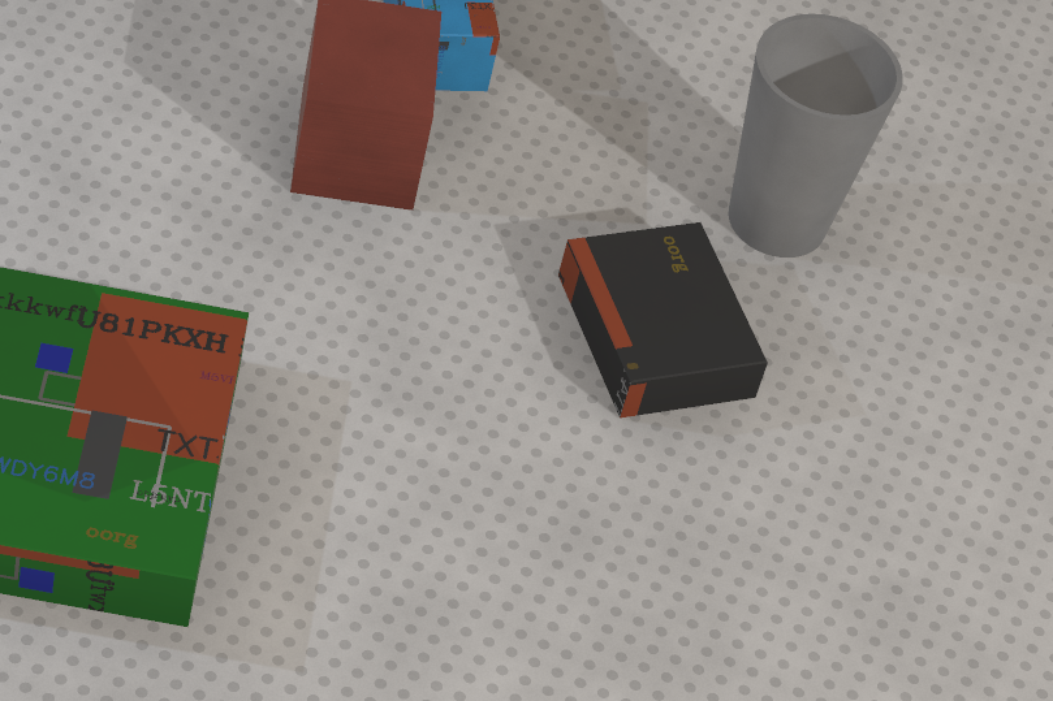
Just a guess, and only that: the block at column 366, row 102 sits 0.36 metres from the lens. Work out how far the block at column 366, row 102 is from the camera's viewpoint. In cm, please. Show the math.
Actual size ≈ 6.2 cm
Opposite edges: (302, 92), (432, 111)
Size in pixels = √((432 − 302)² + (111 − 92)²) = 131 px
Focal length ≈ 3230 px
Depth = focal length × actual size / size in pixels = 3230 × 6.2 / 131 = 152.9 cm
